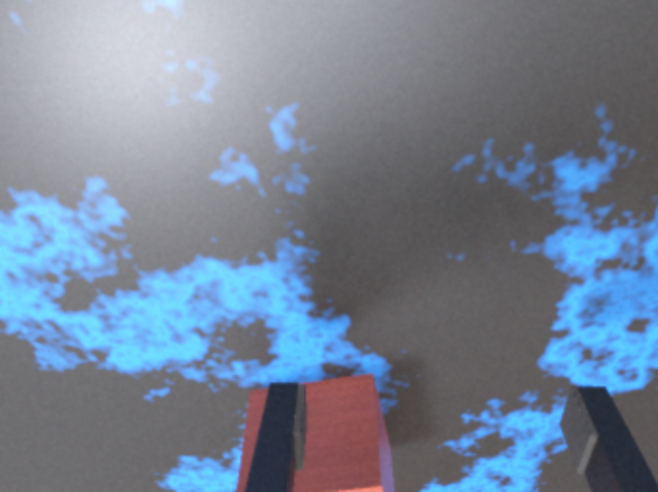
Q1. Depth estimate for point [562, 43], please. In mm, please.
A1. Depth: 115 mm.

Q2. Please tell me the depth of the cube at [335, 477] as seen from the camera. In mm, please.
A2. Around 143 mm.

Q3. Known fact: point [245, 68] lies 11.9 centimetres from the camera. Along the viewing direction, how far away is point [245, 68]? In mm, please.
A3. The stated value is 119 mm.

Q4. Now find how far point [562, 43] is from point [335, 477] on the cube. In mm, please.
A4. It comes to 109 mm.

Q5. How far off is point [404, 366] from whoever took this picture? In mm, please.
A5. 167 mm.

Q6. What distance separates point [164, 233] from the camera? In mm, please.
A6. 141 mm.

